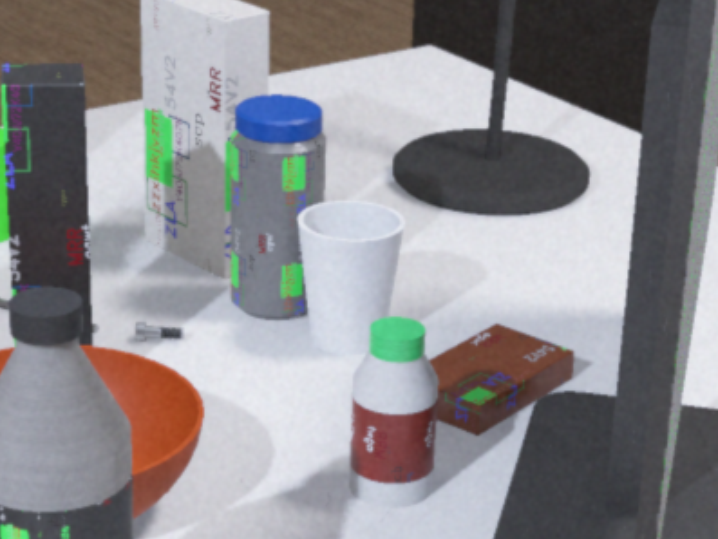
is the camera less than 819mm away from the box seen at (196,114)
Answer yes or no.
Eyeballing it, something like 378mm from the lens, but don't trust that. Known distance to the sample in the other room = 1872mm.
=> no
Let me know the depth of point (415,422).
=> ~1041mm
